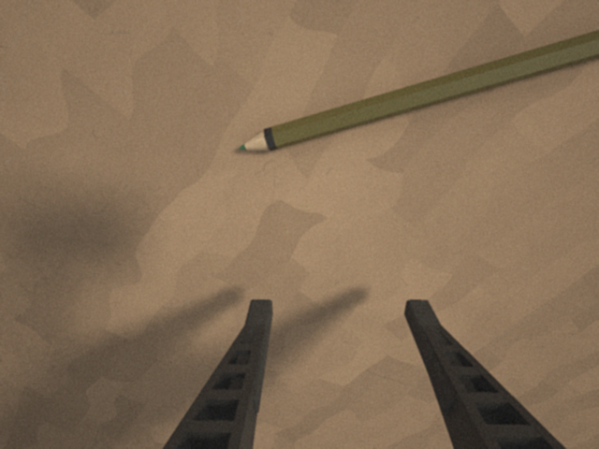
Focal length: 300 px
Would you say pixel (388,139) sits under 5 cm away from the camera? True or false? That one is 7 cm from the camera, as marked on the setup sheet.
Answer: False
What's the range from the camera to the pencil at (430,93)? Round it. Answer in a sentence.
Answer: Along the camera's viewing axis, the pencil at (430,93) is 6 cm out.
